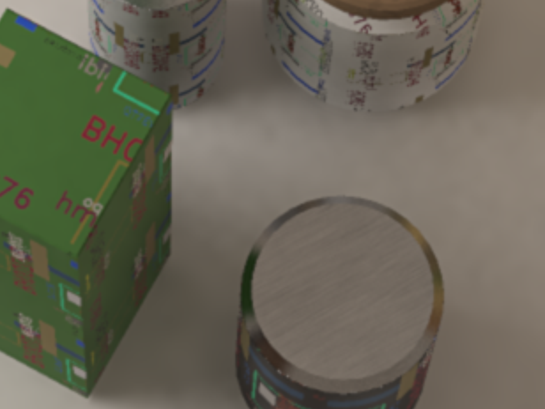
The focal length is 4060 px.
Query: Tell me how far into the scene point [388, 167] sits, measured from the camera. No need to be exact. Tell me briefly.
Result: About 1.6 meters.
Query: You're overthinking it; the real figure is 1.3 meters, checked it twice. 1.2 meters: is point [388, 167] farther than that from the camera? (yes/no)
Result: yes
